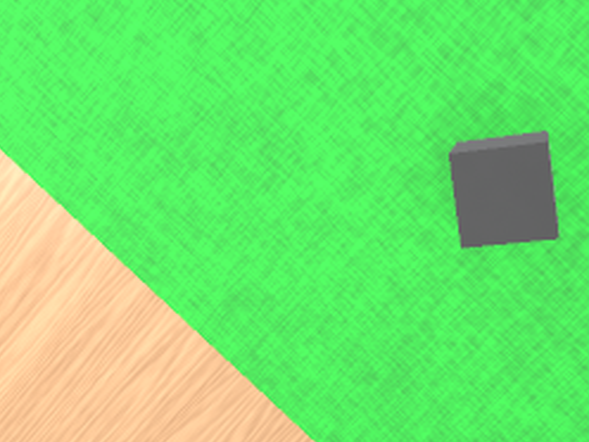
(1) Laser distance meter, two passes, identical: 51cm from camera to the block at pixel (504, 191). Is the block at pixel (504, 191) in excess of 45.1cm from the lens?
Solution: Yes.
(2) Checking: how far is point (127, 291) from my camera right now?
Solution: Seen from the camera, point (127, 291) lies at a depth of 177.5cm.
